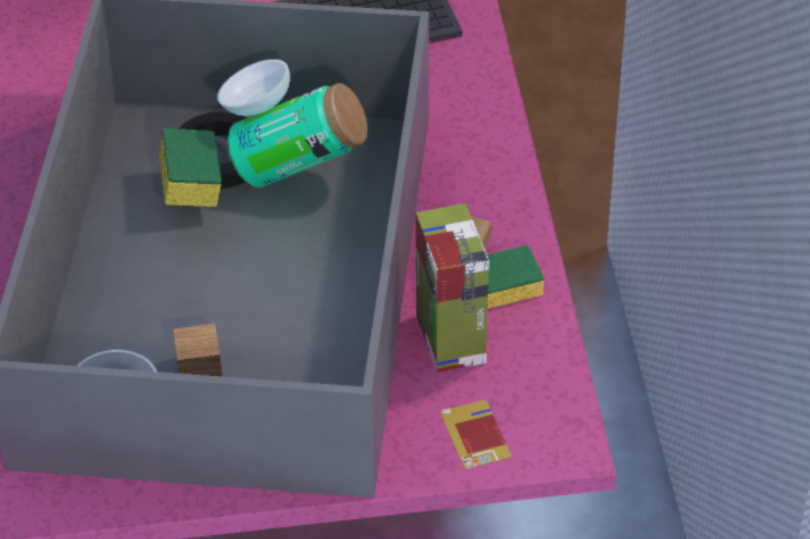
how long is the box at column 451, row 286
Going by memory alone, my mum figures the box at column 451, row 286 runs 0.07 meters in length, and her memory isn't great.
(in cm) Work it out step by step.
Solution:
Distance: about 249.0 cm
Endpoints: (451, 206), (454, 369)
Apparent size = sqrt((454 - 451)^2 + (369 - 206)^2) = 163 px
Focal length: about 2260 px
Real size = distance * apparent size / focal length = 249.0 * 163 / 2260 = 18.0 cm
